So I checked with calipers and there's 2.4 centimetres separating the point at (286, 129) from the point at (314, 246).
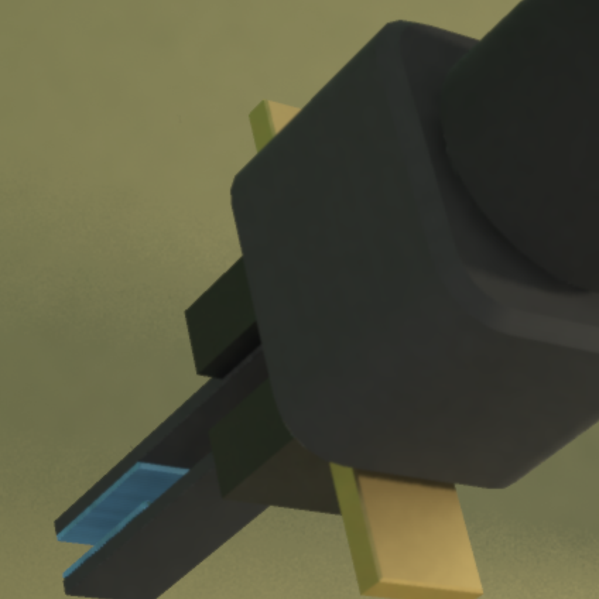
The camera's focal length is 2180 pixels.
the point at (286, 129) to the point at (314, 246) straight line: 2.4 centimetres.
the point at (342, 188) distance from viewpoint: 33.4 centimetres.
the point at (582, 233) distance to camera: 31.2 centimetres.
